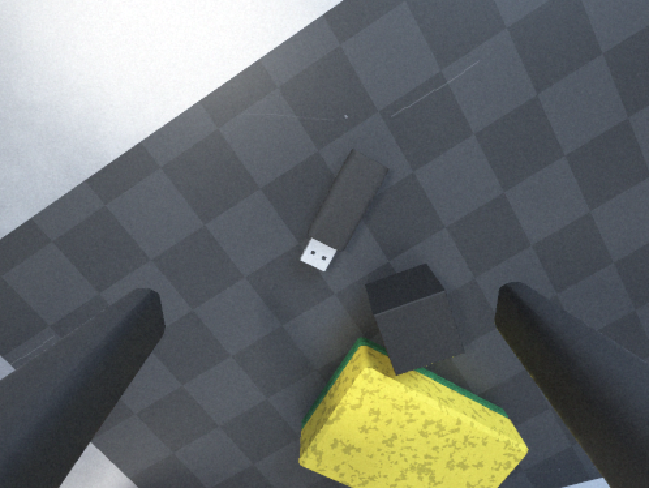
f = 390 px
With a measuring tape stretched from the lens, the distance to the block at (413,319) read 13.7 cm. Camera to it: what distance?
13.7 cm.

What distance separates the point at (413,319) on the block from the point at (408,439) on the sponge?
5.5 cm.

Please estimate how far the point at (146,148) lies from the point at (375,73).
8.8 cm.

